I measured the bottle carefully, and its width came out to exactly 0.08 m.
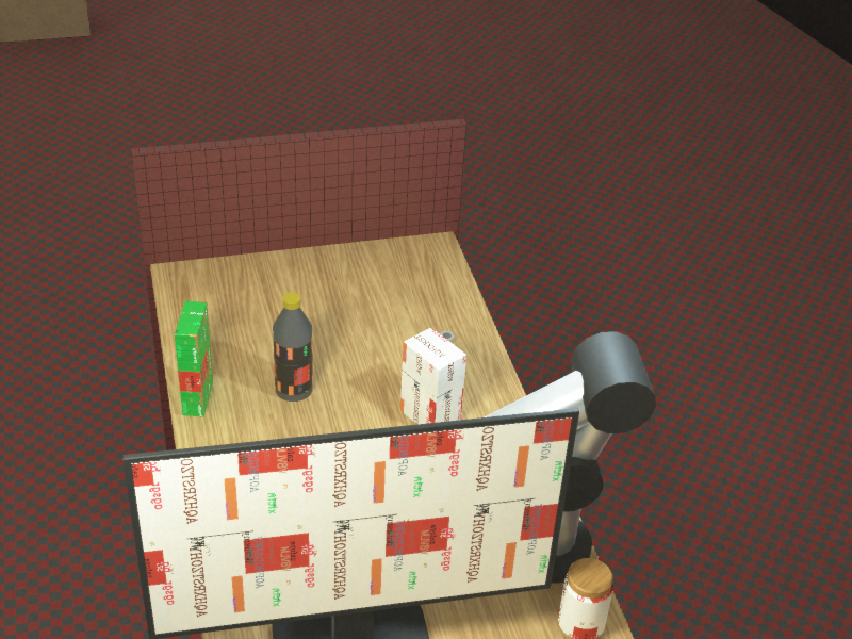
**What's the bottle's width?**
0.08 m

